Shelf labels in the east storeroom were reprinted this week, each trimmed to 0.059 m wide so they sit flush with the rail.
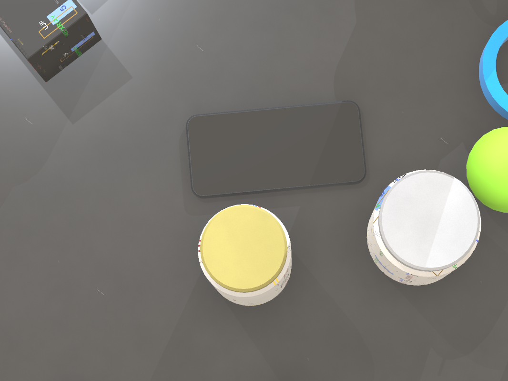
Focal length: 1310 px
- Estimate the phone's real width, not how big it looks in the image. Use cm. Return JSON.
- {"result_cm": 7.5}
